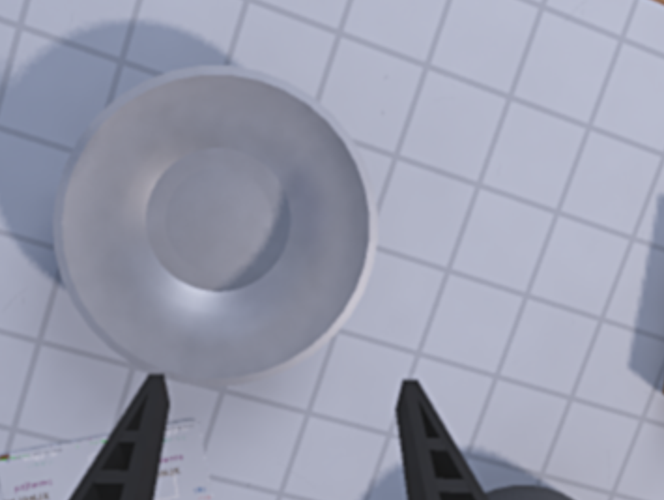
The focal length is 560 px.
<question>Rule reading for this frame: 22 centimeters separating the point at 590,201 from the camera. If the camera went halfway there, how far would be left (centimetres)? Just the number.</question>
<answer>11</answer>
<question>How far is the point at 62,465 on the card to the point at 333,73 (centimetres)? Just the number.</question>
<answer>16.7</answer>
